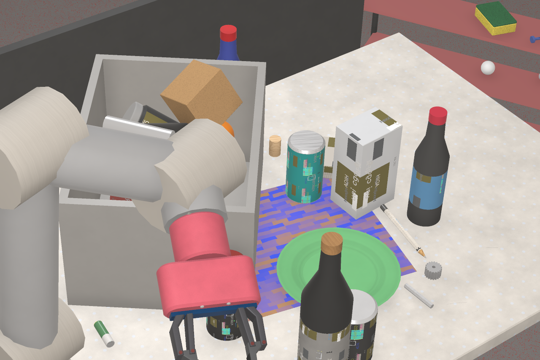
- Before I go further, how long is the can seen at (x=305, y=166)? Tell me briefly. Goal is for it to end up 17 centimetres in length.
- I make the can seen at (x=305, y=166) about 13 centimetres.
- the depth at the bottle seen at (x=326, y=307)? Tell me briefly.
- The bottle seen at (x=326, y=307) sits about 179 centimetres away.
